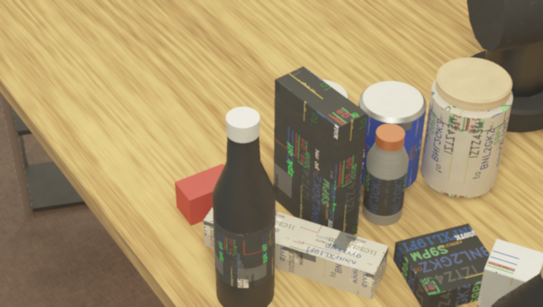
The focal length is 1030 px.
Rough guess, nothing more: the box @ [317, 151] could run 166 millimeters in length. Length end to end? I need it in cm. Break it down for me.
Distance ≈ 108.2 cm
Edges: (318, 224), (321, 79)
Span in the image = √((321 - 318)² + (224 - 79)²) = 145 px
Real span = distance · span in the image / focal length = 108.2 · 145 / 1030 = 15.2 cm
